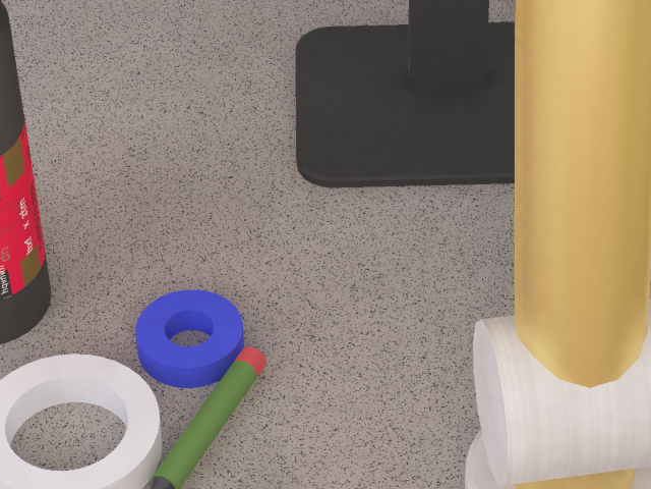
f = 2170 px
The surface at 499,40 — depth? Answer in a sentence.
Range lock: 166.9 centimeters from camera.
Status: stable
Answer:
The camera is separated from the surface at 499,40 by 166.9 centimeters.
